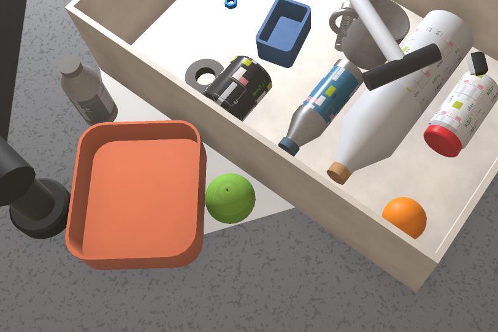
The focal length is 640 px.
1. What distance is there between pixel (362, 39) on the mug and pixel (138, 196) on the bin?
15.9 inches
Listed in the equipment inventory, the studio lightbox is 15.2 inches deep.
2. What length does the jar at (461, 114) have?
5.4 inches
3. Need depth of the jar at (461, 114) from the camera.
36.4 inches
